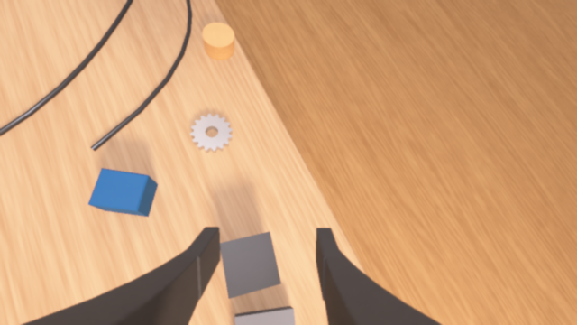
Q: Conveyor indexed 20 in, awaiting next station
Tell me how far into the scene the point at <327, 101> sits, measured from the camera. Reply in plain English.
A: 52.6 in.
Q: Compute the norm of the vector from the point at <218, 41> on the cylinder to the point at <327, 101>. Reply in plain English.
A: Approximately 42.5 in.
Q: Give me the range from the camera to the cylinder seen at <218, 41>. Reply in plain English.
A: It's about 11.9 in away.
